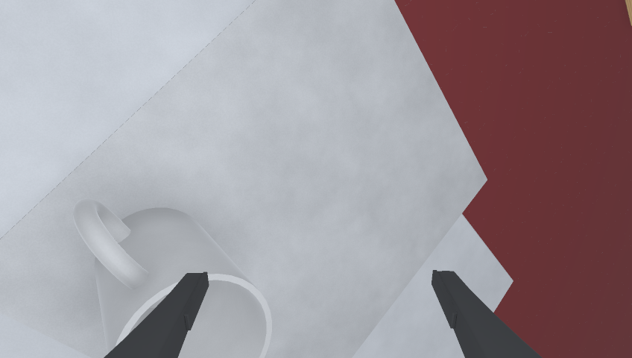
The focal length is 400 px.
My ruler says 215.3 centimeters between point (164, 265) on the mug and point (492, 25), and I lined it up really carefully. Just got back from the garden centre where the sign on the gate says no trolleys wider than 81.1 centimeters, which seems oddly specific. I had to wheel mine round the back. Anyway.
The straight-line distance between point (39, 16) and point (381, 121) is 34.3 centimeters.
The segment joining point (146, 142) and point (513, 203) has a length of 249.8 centimeters.
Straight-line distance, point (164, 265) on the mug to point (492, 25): 215.3 centimeters.
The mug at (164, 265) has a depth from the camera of 26.2 centimeters.
